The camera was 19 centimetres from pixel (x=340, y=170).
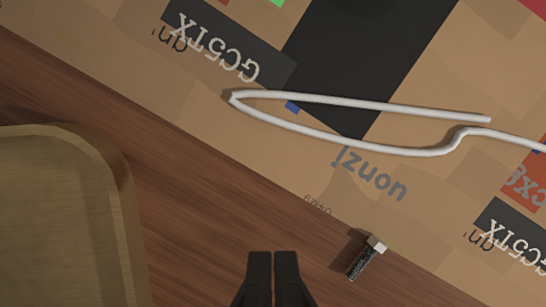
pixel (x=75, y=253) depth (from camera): 19.6 centimetres
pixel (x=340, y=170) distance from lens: 19 centimetres
